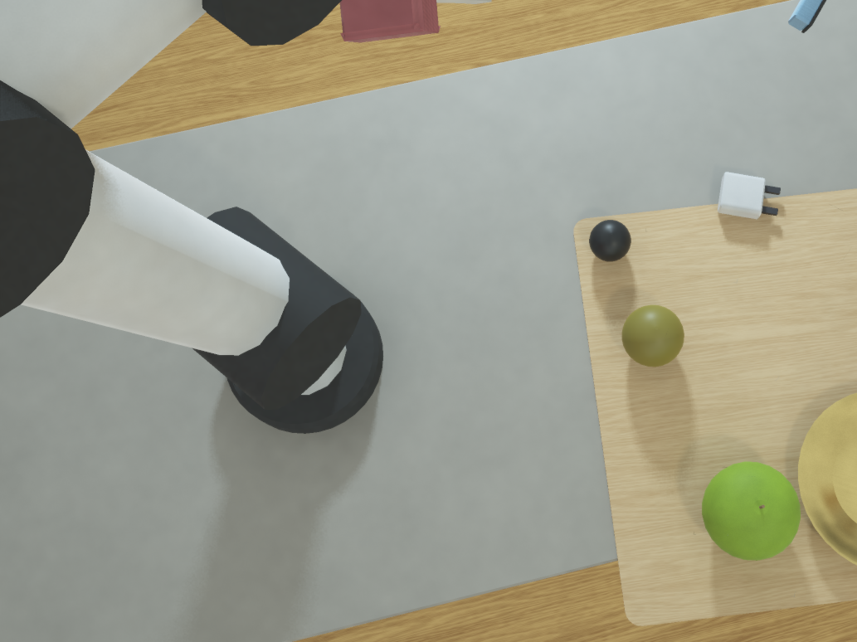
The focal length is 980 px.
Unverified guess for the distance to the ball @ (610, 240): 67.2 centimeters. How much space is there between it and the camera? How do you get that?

Real span ≈ 3.9 cm
Edges: (595, 255), (625, 226)
Apparent span = √((625 − 595)² + (255 − 226)²) = 42 px
Distance = focal length × real span / apparent span = 980 × 3.9 / 42 = 91.0 cm
